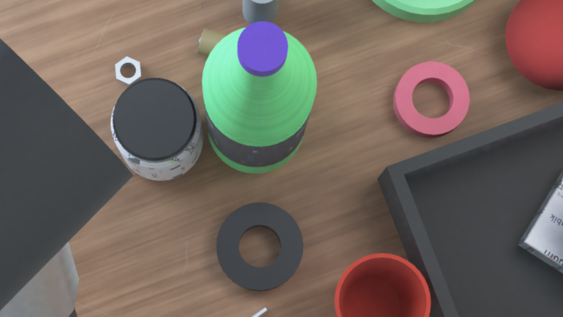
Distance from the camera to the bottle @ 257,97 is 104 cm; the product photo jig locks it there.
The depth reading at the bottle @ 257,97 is 104 cm.
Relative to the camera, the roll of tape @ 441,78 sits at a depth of 127.9 cm.
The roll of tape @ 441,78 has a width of 6.4 cm.
